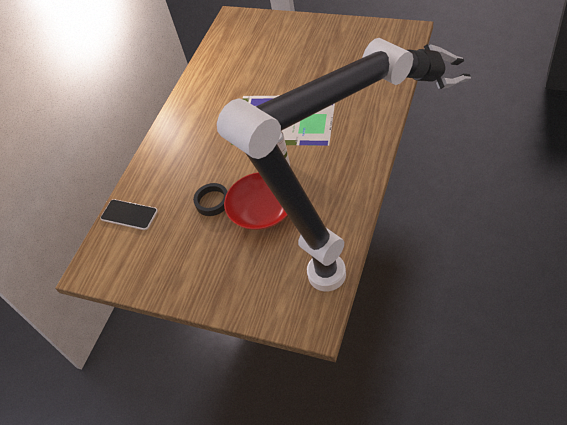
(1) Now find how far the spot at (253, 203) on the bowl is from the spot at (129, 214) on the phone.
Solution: Close to 0.4 m.
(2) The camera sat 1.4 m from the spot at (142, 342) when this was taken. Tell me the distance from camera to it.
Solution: 1.4 m, going by the figure you gave.
